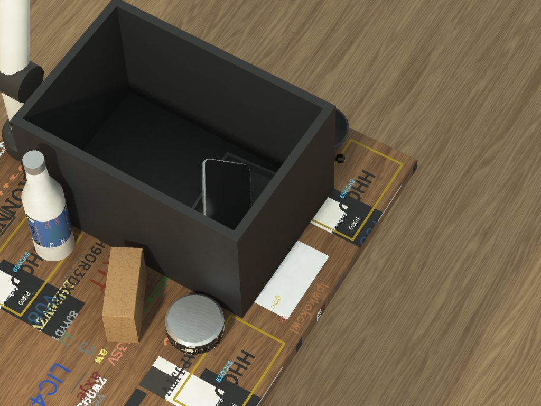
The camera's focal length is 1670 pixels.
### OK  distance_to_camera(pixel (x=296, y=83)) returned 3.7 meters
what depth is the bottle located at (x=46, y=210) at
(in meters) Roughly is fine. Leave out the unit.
2.4

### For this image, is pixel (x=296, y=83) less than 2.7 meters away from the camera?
no

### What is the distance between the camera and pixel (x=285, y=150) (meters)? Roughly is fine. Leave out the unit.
2.5

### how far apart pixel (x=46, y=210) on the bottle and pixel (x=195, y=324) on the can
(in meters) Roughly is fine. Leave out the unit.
0.3

